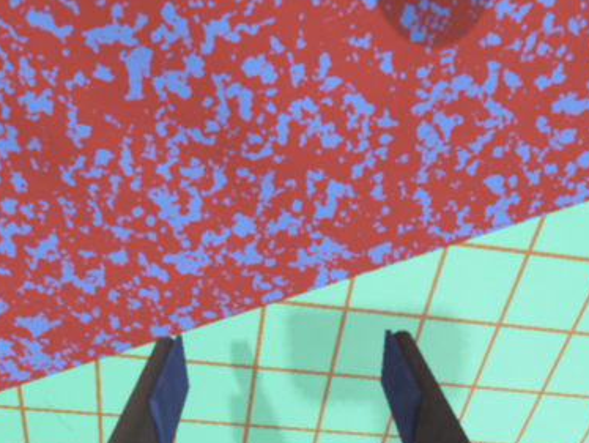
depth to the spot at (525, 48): 133 millimetres
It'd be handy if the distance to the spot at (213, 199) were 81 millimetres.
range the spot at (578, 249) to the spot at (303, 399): 133 millimetres
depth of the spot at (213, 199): 141 millimetres
